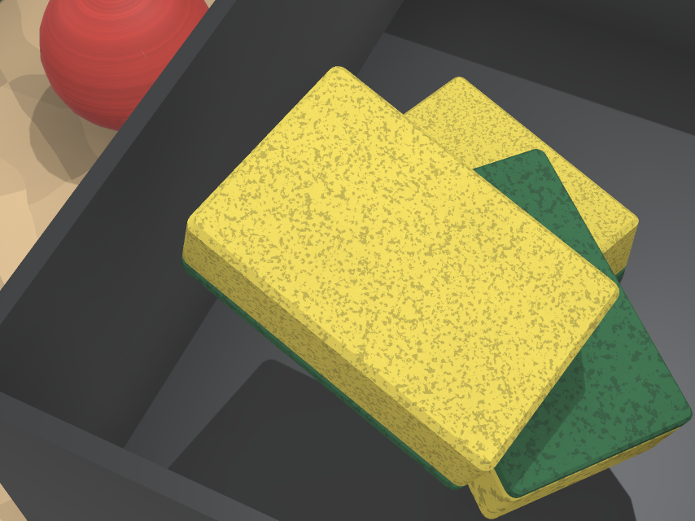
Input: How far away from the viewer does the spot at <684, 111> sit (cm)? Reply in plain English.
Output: About 49.5 cm from the camera.
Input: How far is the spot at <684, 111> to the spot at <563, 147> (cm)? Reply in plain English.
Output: Approximately 5.4 cm.
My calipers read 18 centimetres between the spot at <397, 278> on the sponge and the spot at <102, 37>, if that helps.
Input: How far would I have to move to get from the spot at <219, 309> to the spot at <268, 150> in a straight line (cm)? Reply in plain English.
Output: Straight line: 12.8 cm.
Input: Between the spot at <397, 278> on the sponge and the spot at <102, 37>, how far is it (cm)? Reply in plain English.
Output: That's given as 18 cm.
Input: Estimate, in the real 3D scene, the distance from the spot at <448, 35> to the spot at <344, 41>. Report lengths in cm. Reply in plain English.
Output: 5.9 cm
